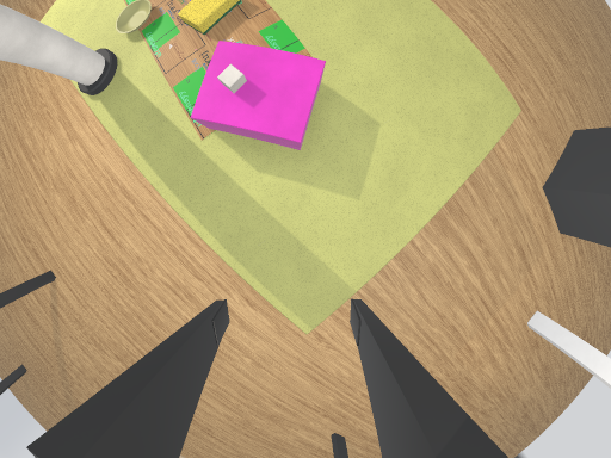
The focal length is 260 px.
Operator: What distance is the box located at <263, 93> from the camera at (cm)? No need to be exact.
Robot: around 27 centimeters
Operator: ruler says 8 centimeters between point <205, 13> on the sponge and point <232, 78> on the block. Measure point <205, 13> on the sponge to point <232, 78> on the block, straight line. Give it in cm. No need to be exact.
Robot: 8 centimeters
